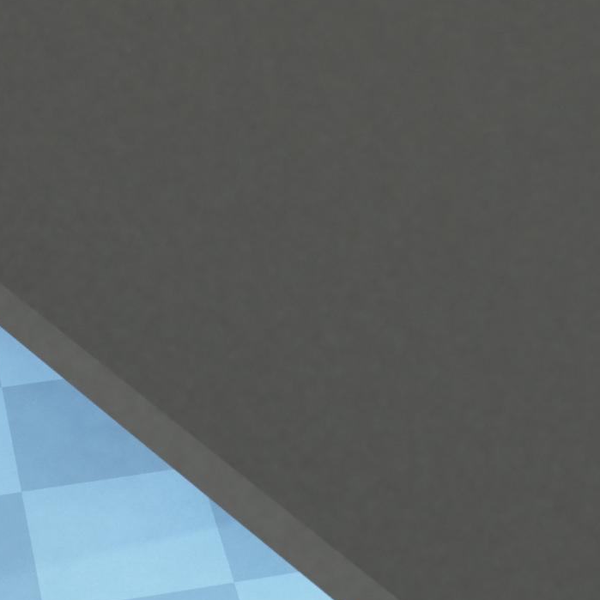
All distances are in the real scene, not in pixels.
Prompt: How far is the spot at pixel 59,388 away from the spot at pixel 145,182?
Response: 23.6 centimeters

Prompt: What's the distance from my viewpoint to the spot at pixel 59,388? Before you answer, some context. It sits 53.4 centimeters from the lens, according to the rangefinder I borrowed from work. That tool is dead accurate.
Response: 53.4 centimeters

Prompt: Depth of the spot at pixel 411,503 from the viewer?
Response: 27.9 centimeters

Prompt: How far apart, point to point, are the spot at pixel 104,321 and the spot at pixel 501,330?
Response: 10.1 centimeters

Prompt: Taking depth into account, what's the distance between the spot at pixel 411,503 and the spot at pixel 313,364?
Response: 2.4 centimeters

